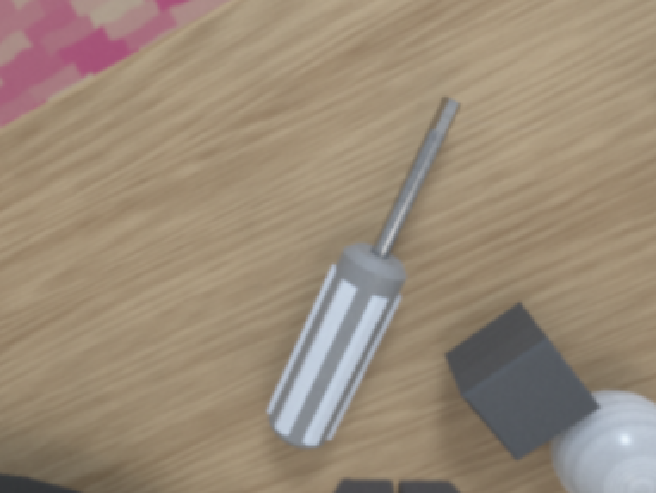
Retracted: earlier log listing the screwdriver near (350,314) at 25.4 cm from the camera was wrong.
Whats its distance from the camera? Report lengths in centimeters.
approx. 22.6 cm
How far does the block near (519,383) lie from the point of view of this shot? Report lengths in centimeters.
approx. 22.5 cm
